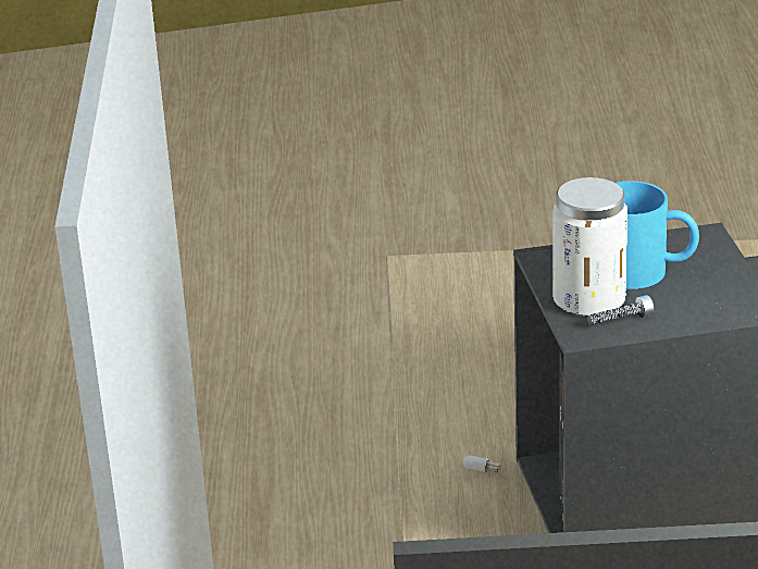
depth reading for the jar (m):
2.36
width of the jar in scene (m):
0.08
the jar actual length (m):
0.15
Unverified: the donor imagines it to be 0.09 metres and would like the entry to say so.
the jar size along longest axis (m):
0.15
